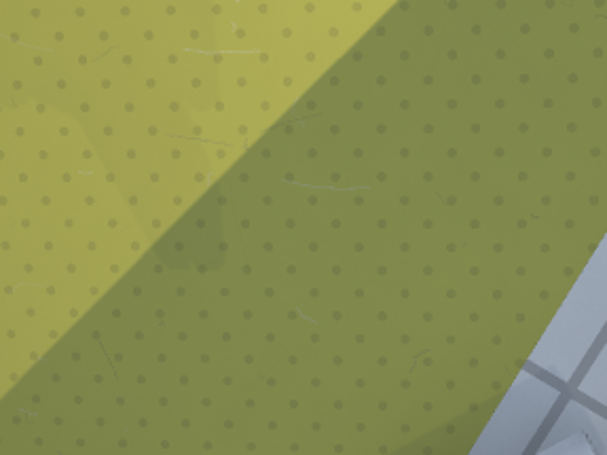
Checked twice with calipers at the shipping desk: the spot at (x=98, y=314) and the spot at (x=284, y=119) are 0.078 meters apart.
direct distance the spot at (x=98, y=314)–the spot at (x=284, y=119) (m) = 0.078
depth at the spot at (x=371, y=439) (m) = 0.252
